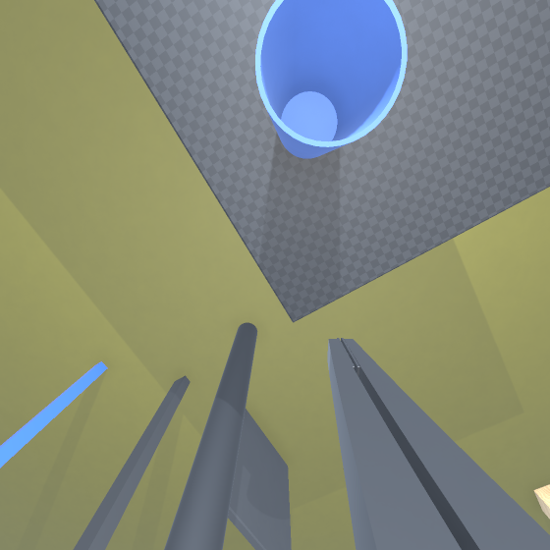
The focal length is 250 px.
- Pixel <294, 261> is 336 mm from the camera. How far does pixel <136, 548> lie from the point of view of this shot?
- approx. 1814 mm
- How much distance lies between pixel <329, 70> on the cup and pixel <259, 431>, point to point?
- approx. 1712 mm
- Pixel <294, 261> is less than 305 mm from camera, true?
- no
